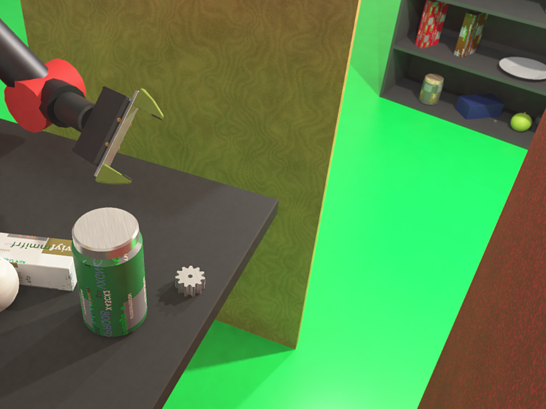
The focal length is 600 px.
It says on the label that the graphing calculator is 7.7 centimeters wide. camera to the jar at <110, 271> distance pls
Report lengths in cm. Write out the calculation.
Physical size ≈ 6.9 cm
Edge pixels: (76, 277), (144, 266)
Size in pixels = √((144 − 76)² + (277 − 266)²) = 69 px
Depth = focal length × physical size / size in pixels = 600 × 6.9 / 69 = 60.0 cm
